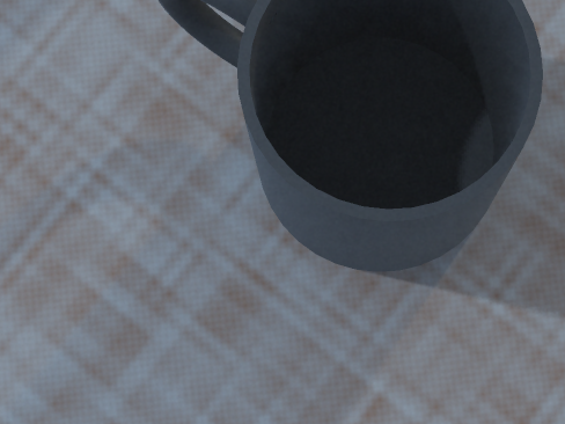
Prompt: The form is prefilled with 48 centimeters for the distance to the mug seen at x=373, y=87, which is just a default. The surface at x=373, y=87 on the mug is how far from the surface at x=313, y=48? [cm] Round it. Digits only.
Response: 2

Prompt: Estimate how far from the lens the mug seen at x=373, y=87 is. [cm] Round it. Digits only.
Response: 43

